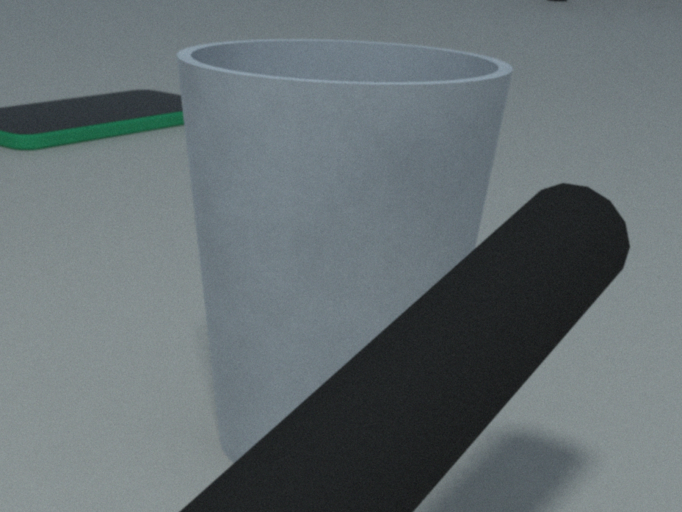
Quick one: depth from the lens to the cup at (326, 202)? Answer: 24cm
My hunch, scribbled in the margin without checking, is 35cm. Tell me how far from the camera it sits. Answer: 24cm
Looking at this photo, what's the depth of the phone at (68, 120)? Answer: 63.3cm
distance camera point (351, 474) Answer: 15.4cm
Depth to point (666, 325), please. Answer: 38.5cm
